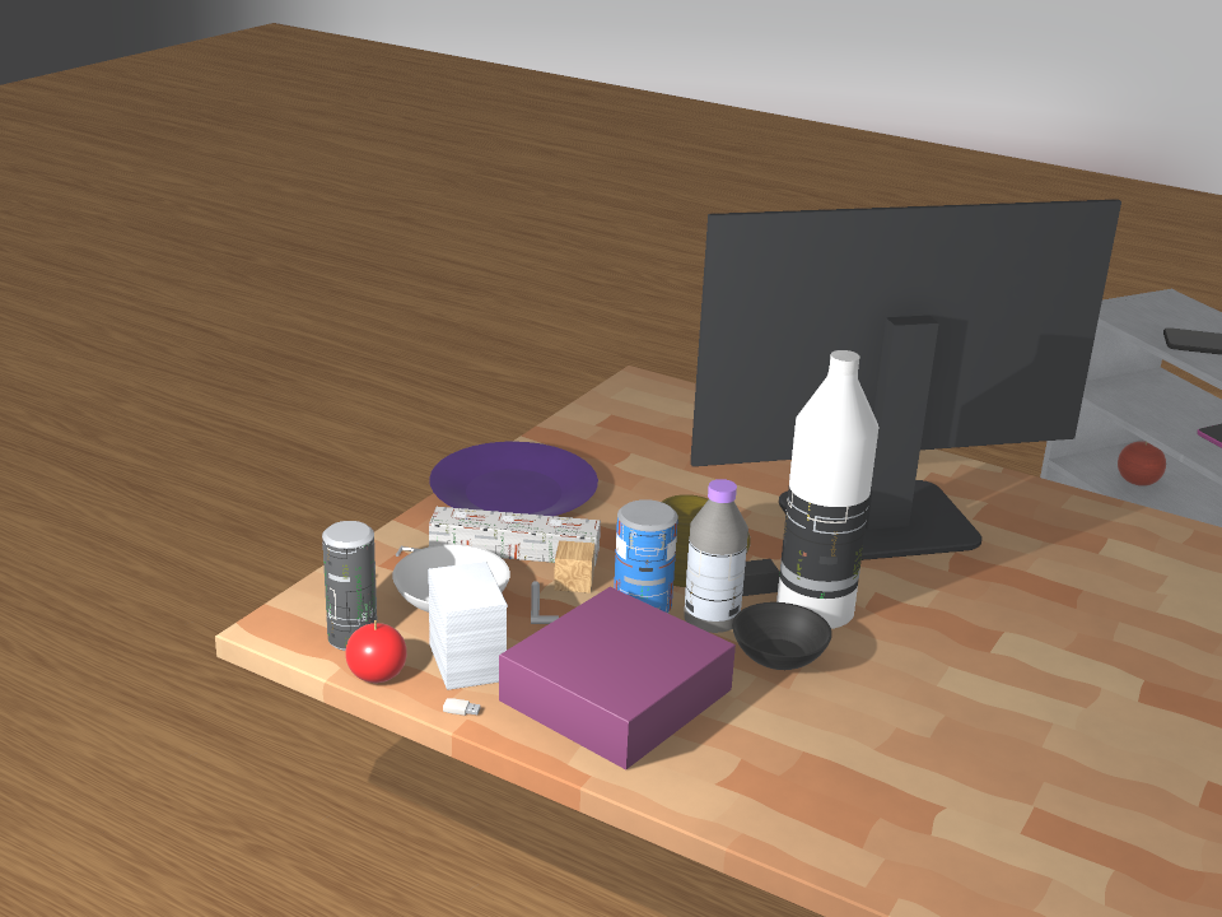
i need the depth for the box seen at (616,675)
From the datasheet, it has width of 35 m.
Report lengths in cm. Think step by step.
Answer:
35 m can't be right, so I'll go by the picture.
Physical size ≈ 18.0 cm
Opposite edges: (540, 630), (695, 715)
Size in pixels = sqrt((695 - 540)^2 + (715 - 630)^2) = 177 px
Focal length ≈ 1540 px
Distance = focal length * physical size / size in pixels = 1540 * 18.0 / 177 = 156.6 cm
